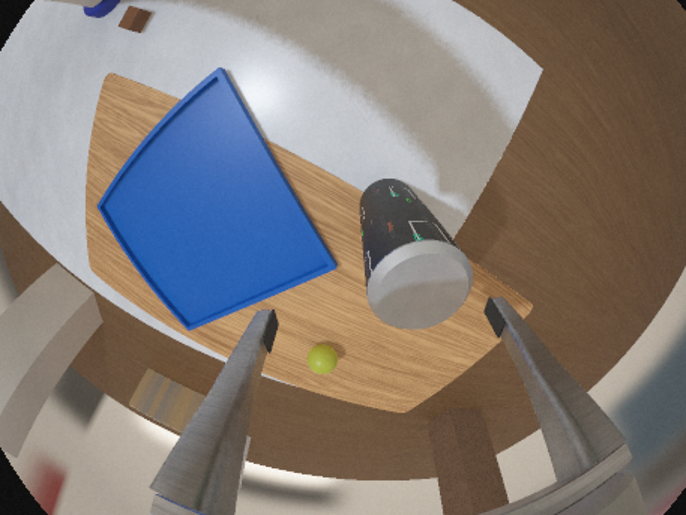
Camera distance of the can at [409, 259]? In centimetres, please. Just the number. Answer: 10.3
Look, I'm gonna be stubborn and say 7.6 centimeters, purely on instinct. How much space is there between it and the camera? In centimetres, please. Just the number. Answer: 10.3
